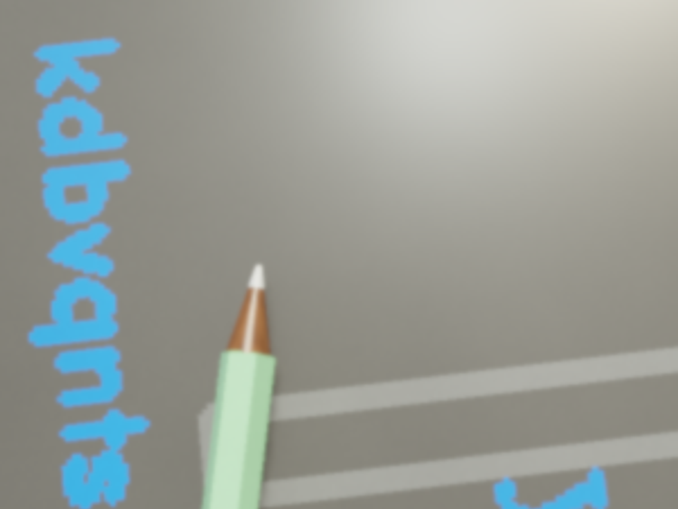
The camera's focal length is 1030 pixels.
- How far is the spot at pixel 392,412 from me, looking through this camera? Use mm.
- Along the camera's viewing axis, the spot at pixel 392,412 is 143 millimeters out.
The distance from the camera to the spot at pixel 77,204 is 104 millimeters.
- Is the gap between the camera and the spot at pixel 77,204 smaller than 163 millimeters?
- yes
